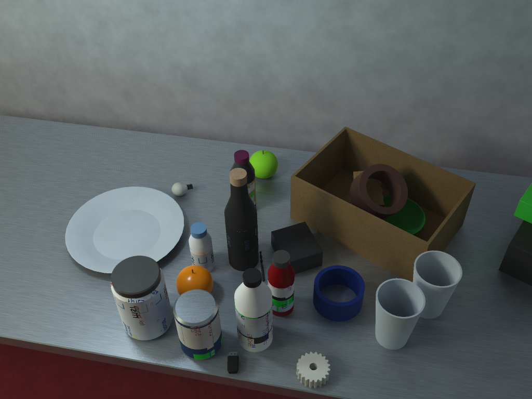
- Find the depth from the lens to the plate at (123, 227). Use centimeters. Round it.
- 124 centimeters or so.
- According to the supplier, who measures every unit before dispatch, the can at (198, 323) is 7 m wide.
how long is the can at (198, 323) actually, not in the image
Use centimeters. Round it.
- 12 centimeters, roughly.
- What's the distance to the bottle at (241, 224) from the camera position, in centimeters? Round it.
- The bottle at (241, 224) sits about 107 centimeters away.
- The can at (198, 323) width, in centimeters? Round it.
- About 7 centimeters, going by the photo. Is 7 m a typo?
